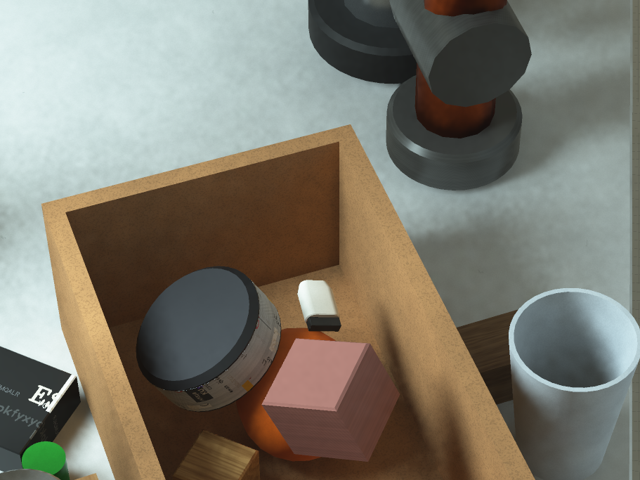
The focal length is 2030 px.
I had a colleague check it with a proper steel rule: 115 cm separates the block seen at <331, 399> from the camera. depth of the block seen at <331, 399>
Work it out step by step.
Depth ≈ 115.0 cm (as stated)
So the depth is 115.0 cm.
